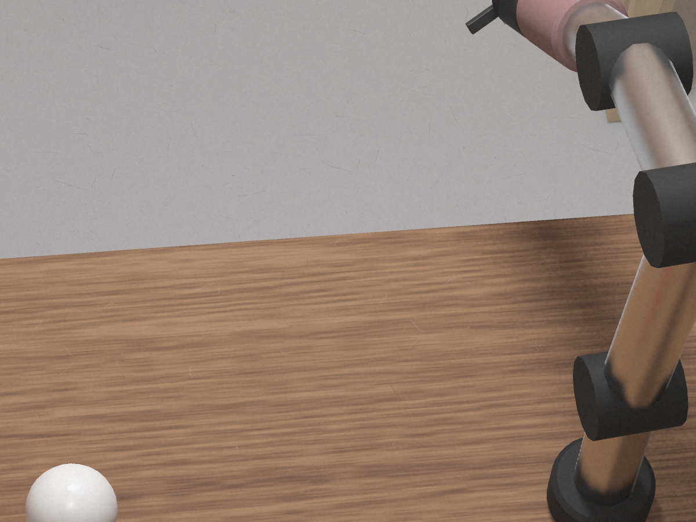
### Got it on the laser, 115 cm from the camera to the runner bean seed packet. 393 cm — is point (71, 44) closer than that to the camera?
yep

